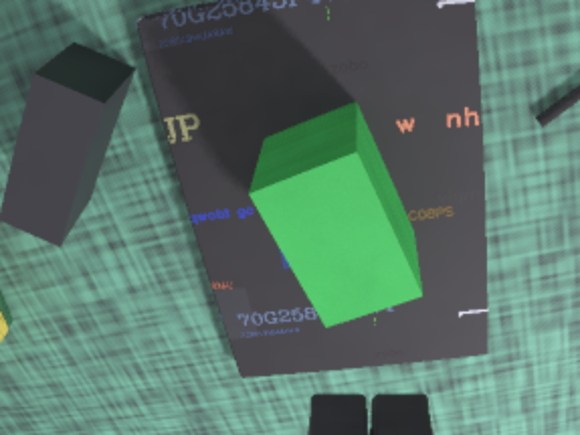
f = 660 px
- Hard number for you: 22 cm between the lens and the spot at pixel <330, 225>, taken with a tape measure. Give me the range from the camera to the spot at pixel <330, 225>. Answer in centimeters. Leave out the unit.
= 22
